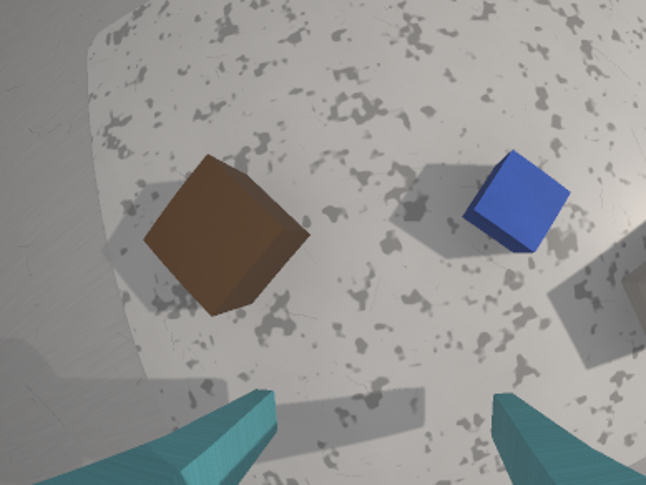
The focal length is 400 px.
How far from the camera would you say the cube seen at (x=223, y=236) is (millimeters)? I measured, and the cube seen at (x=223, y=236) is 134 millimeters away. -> 134 millimeters
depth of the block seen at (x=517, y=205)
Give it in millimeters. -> 128 millimeters
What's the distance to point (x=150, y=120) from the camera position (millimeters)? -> 188 millimeters
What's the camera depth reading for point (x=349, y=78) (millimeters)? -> 169 millimeters
